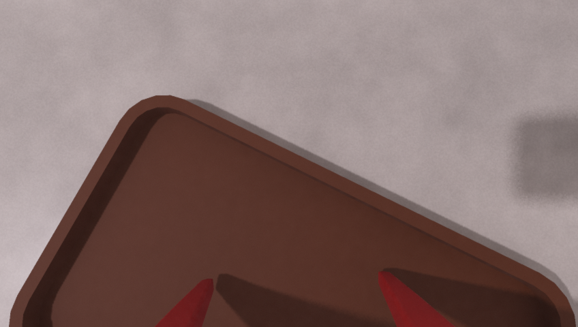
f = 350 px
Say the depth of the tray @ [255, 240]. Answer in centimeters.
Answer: 14.4
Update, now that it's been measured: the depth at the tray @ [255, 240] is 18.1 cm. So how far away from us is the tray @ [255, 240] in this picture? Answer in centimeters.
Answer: 18.1
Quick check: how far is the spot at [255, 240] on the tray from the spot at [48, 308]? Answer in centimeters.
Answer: 11.2
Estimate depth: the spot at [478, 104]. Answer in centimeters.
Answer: 19.1
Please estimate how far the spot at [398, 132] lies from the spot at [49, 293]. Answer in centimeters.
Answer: 20.2
